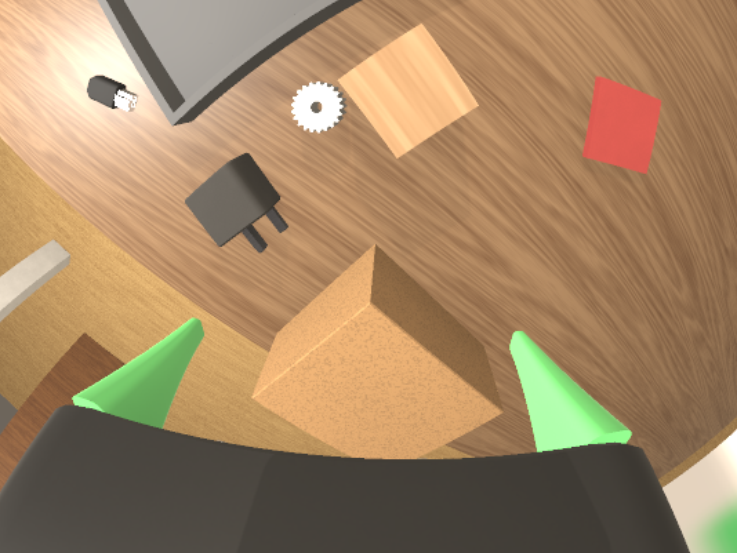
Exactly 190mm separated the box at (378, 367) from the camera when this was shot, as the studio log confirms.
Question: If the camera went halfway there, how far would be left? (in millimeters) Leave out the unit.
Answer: 95

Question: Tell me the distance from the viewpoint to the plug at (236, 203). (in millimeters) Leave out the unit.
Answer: 187

